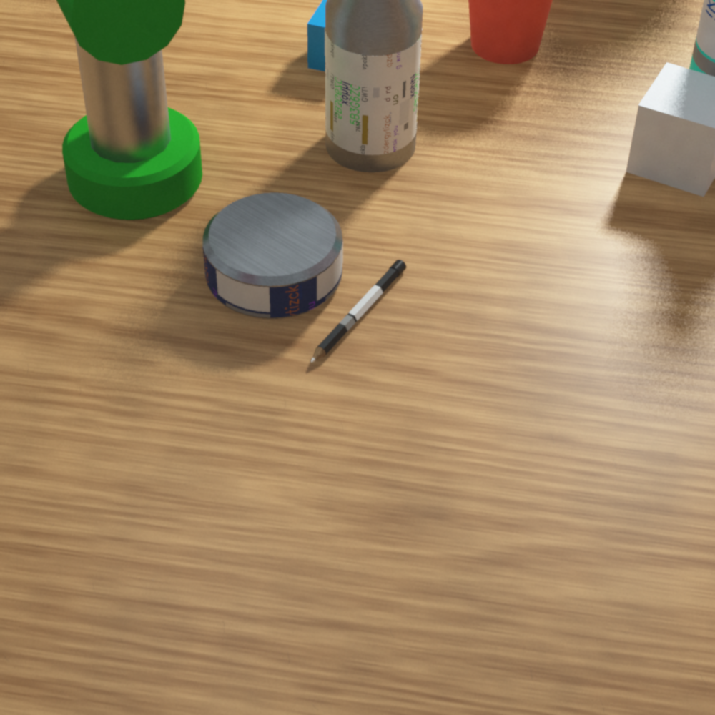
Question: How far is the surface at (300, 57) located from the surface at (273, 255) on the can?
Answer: About 261 millimetres.

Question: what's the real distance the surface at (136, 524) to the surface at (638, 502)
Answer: About 268 millimetres.

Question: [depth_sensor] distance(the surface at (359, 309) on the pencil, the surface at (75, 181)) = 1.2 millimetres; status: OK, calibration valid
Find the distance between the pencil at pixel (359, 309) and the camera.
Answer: About 848 millimetres.

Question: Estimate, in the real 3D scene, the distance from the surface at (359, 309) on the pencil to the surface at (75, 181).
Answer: About 208 millimetres, going by the photo. Is 1.2 millimetres a typo?

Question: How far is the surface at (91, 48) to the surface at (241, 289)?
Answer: About 164 millimetres.

